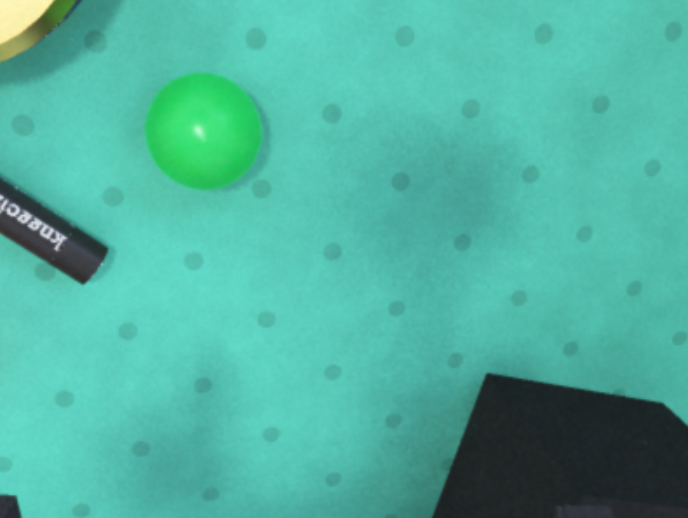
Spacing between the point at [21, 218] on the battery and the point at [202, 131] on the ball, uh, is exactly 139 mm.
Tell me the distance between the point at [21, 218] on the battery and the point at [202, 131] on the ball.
139 mm
